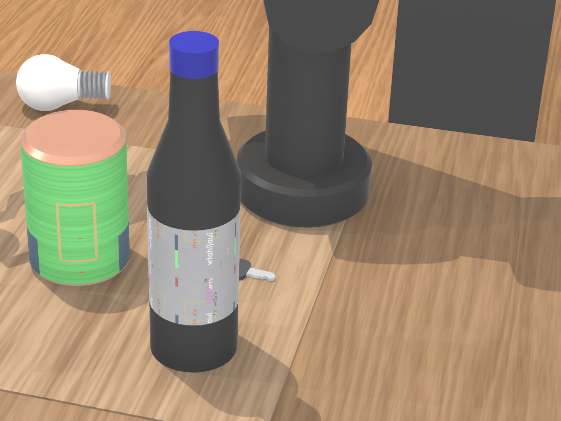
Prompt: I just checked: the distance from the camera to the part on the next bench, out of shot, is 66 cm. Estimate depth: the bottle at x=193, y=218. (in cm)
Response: 87.6 cm.

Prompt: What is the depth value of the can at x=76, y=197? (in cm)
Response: 97.4 cm.

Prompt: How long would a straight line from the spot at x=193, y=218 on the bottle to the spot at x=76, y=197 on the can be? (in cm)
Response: 13.2 cm.

